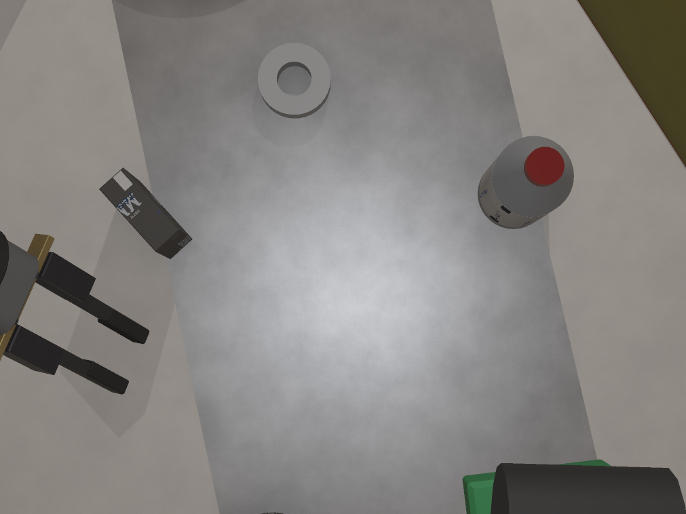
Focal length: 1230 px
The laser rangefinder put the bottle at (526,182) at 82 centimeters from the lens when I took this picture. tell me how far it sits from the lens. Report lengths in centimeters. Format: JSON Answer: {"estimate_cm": 82}
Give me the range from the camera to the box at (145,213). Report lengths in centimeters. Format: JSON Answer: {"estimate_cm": 87.2}
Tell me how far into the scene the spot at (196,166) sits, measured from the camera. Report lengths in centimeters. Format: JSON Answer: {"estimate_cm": 95.3}
